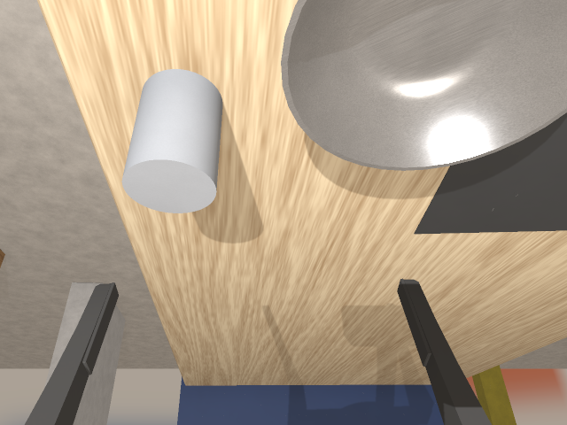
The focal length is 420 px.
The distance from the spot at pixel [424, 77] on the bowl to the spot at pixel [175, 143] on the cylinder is 14.7 cm.
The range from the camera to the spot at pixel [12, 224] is 178.4 cm.
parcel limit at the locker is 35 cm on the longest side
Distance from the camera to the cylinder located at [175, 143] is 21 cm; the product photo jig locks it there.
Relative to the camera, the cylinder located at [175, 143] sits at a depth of 21 cm.
